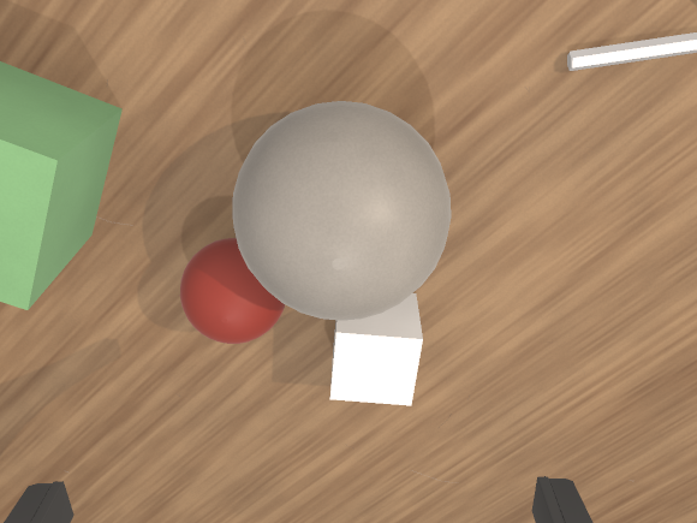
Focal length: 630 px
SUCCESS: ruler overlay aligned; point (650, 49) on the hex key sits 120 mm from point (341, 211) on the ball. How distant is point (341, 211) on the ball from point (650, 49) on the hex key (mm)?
120 mm

